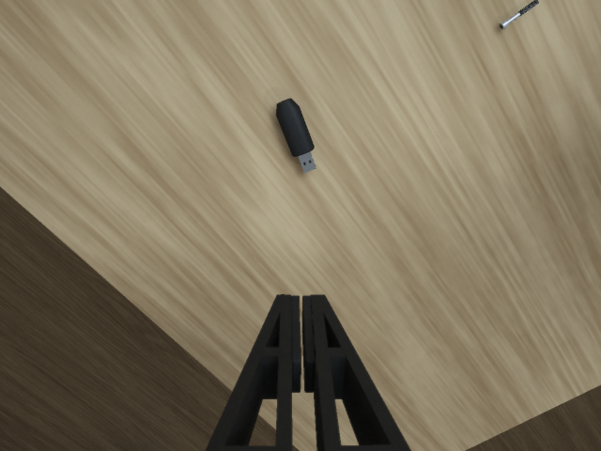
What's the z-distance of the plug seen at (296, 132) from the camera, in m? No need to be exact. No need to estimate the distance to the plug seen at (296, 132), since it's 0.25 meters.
0.25 meters
